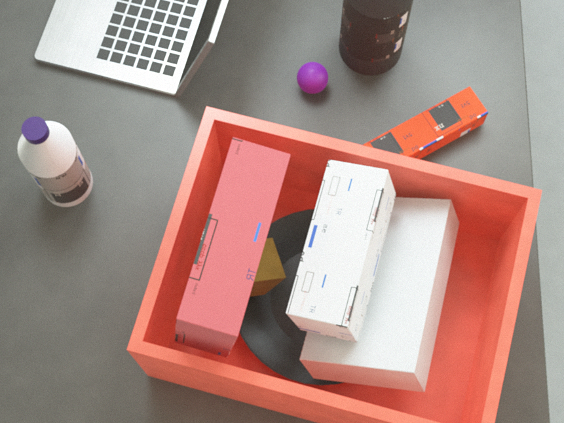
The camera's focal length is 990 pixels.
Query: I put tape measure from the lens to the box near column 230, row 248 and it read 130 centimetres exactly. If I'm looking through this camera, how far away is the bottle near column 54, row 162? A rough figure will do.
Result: about 151 centimetres
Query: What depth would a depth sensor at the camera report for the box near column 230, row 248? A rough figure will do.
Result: 130 centimetres
